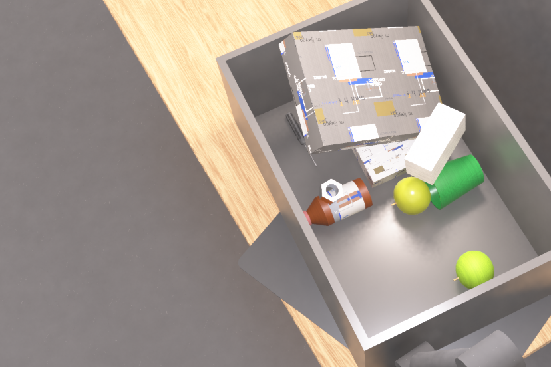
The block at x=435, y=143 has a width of 7 cm.
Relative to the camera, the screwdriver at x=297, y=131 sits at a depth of 167 cm.
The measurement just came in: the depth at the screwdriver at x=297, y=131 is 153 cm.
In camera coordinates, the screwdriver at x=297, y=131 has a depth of 153 cm.
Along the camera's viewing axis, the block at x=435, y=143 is 135 cm out.
